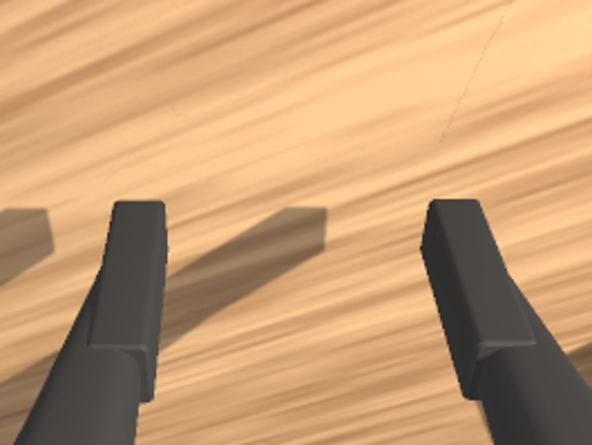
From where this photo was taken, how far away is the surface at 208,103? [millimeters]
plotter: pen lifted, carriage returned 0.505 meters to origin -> approx. 132mm
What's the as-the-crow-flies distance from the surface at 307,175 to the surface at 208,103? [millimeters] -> approx. 23mm
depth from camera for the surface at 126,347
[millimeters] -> approx. 98mm
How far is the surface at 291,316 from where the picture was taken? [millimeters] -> approx. 167mm
